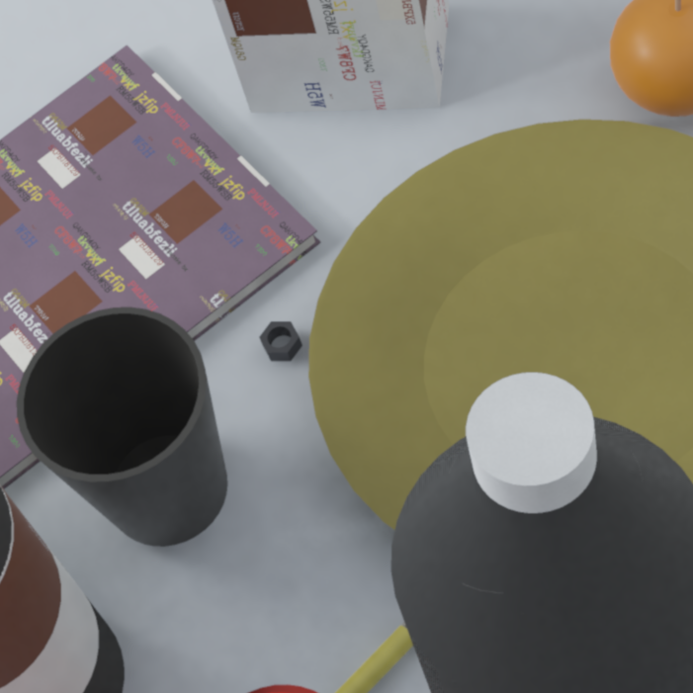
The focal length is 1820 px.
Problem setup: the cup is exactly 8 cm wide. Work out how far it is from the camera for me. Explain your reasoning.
Physical size ≈ 8.0 cm (as stated)
Opposite edges: (77, 491), (199, 350)
Size in the image = √((199 - 77)² + (491 - 350)²) = 186 px
Distance from the camera = focal length × physical size / size in the image = 1820 × 8.0 / 186 = 78.3 cm
